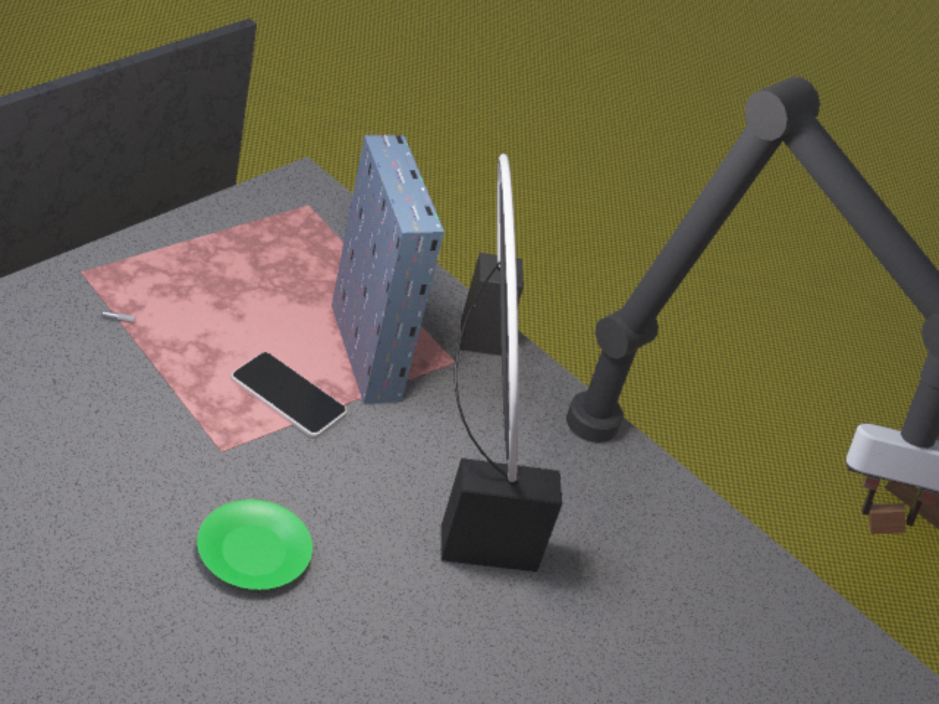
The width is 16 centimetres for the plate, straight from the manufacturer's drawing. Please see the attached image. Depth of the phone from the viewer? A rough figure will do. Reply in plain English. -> That's 248 centimetres.
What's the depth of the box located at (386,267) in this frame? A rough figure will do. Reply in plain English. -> The camera is 235 centimetres from the box located at (386,267).
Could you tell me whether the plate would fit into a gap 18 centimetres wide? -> Yes
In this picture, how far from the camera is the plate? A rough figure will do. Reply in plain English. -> The camera is 225 centimetres from the plate.
